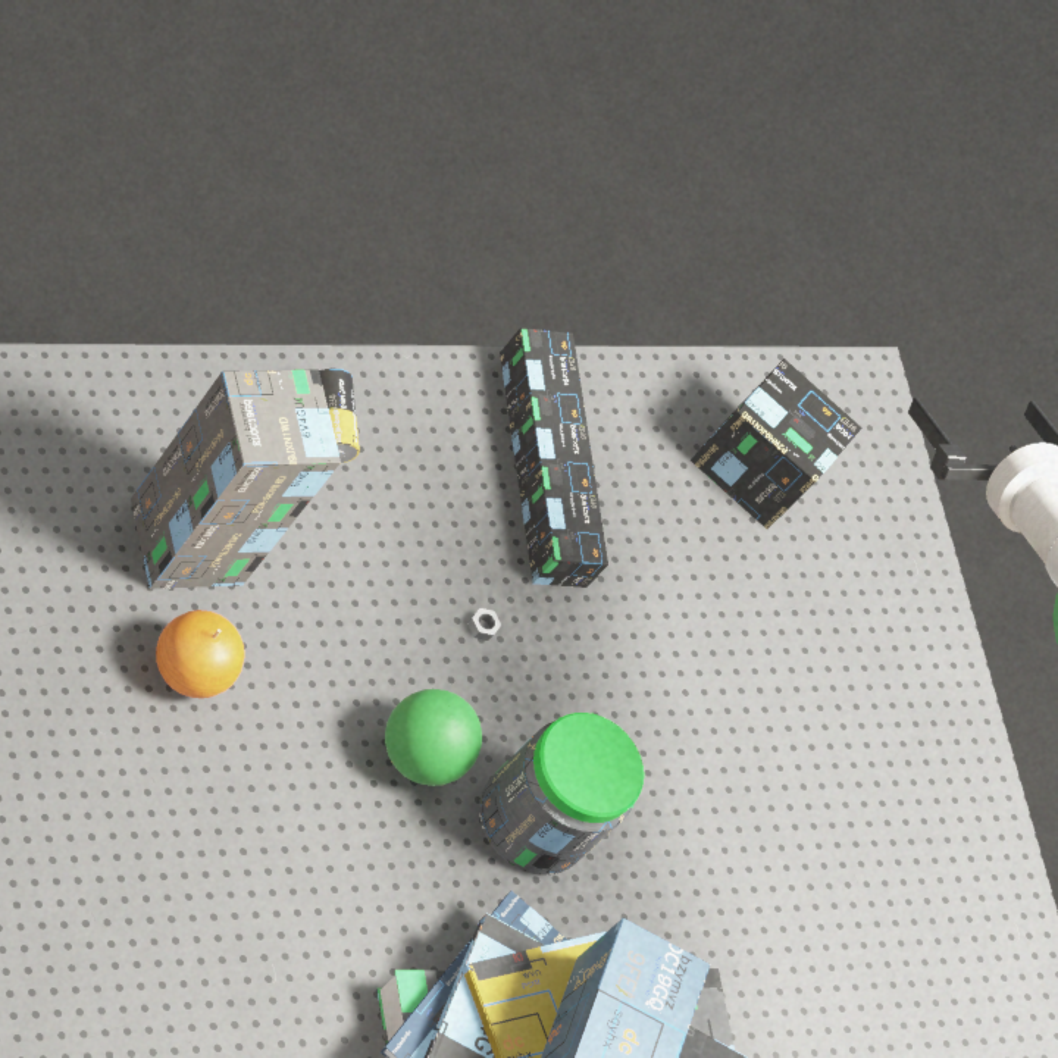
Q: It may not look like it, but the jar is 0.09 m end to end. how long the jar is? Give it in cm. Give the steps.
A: Actual span ~ 9.0 cm (as stated)
So the length is 9.0 cm.
